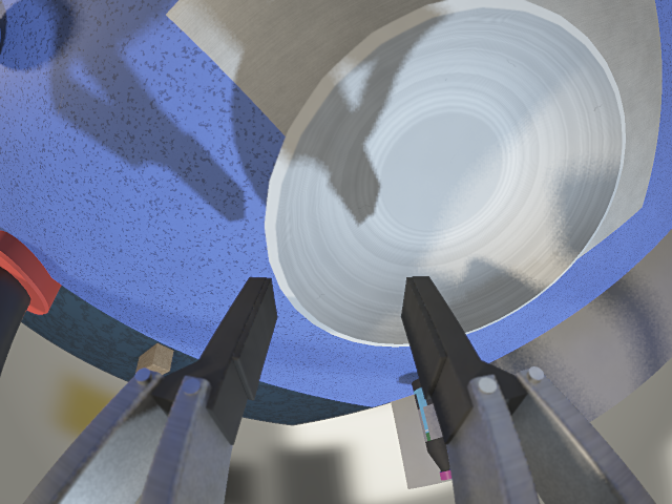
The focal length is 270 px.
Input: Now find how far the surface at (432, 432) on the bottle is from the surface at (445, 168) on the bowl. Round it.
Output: About 0.34 m apart.
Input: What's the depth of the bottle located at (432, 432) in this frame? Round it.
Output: It's about 0.29 m away.
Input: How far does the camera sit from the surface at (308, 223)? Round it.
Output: 0.1 m or so.
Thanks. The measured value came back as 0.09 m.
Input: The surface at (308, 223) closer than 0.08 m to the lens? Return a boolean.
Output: false
